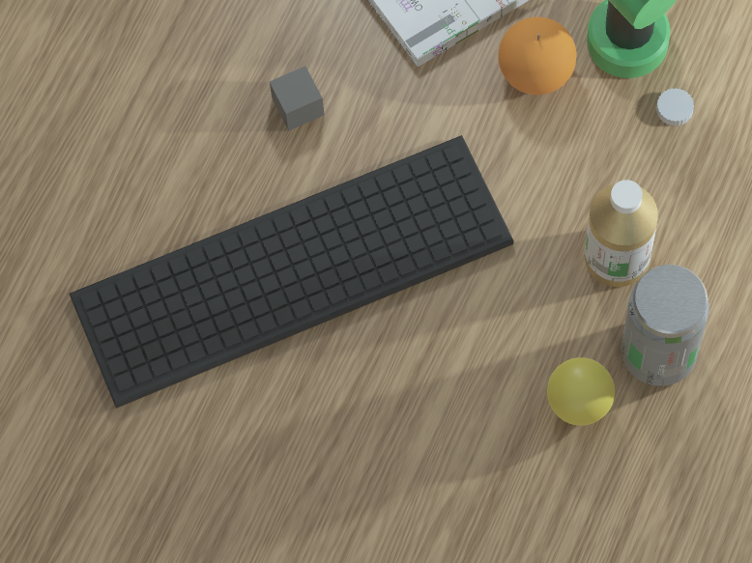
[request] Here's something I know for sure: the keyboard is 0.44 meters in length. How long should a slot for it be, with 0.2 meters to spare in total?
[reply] 0.64 meters
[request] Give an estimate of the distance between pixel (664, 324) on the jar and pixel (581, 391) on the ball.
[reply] around 0.12 meters
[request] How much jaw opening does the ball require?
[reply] around 0.07 meters
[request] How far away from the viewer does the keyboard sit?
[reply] around 2.53 meters
